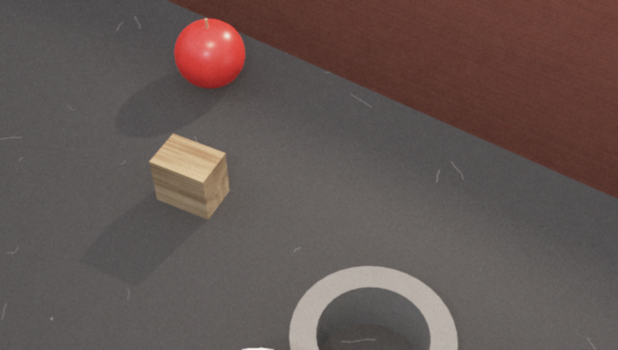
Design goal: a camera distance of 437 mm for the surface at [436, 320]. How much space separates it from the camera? 542 mm.
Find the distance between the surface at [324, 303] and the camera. 550 mm.
